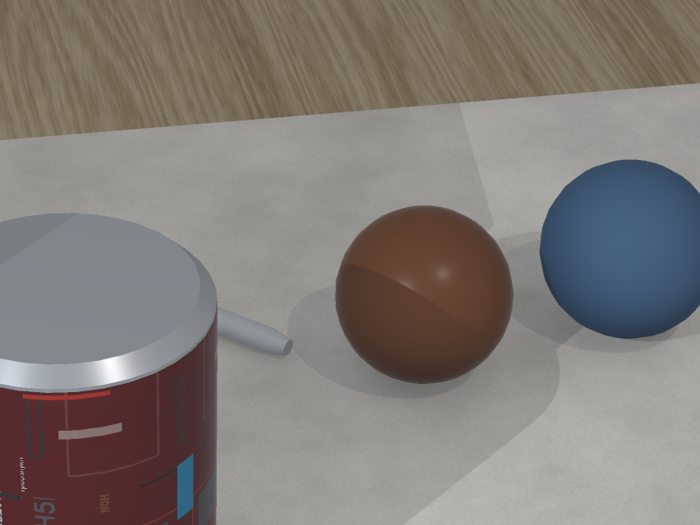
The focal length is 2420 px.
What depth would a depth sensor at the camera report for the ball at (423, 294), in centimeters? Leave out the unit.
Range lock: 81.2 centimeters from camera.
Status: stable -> 81.2
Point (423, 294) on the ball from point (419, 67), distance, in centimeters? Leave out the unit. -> 220.2
